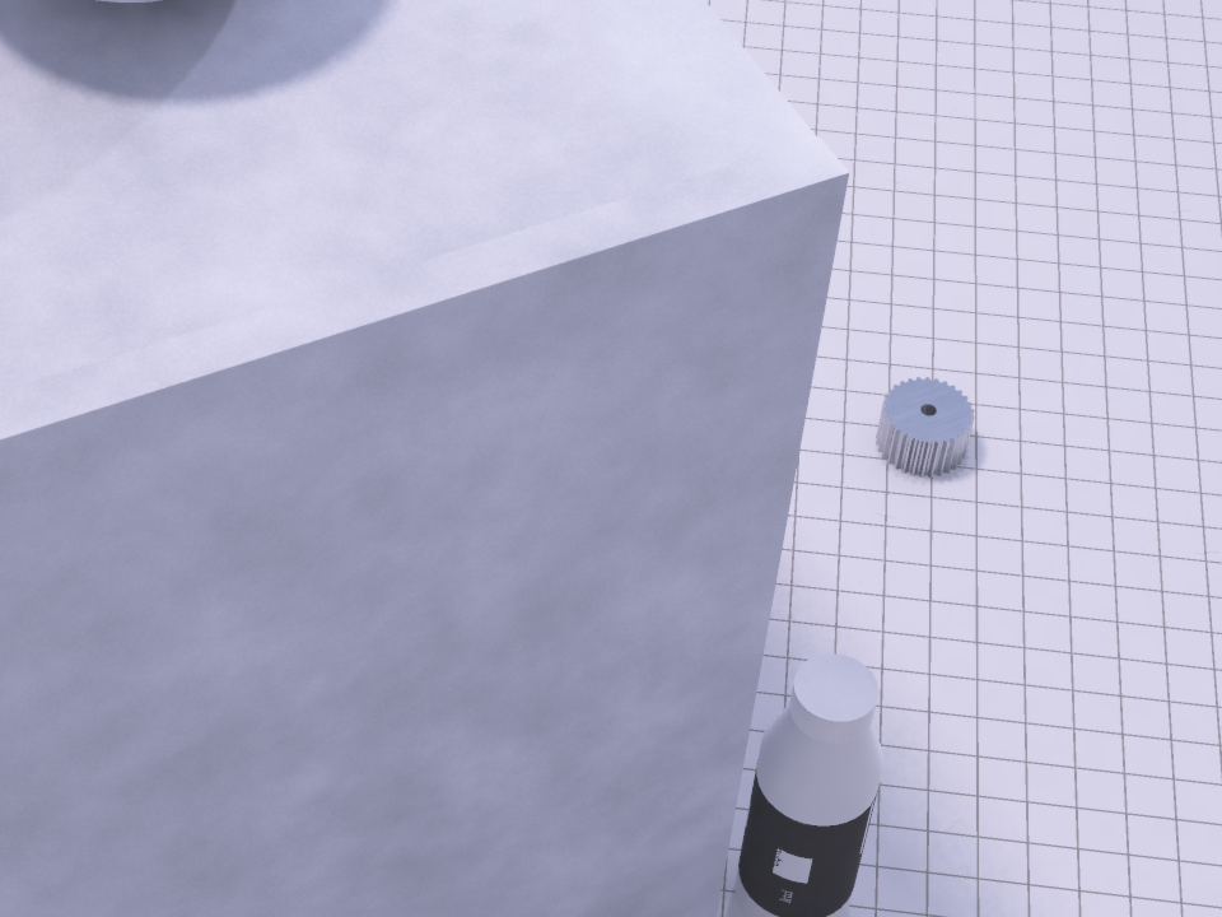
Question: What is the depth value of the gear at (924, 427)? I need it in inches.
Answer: 47.2

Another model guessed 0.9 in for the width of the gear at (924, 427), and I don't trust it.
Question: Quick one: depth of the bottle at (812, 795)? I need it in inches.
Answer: 38.6

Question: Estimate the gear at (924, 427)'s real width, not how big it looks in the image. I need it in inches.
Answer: 1.5

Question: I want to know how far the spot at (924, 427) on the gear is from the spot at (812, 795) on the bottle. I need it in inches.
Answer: 10.6

